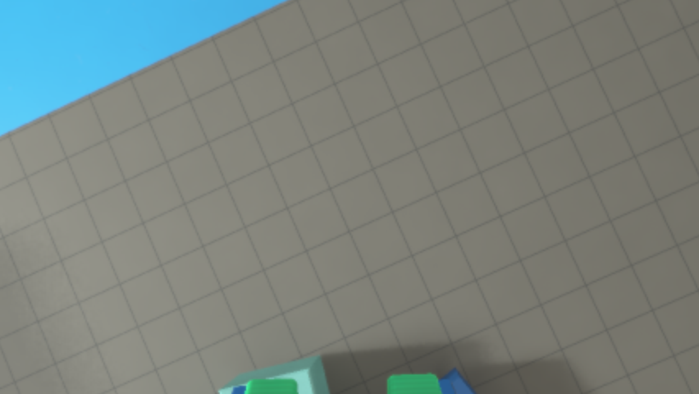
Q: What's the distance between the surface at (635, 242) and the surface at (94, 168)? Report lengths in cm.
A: 34.9 cm
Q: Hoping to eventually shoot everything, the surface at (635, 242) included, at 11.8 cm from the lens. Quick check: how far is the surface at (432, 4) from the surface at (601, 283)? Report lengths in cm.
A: 20.5 cm
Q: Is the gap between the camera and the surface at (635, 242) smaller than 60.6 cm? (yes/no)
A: yes
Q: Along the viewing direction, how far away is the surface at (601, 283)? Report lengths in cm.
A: 42.4 cm
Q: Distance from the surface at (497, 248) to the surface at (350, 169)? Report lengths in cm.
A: 10.6 cm
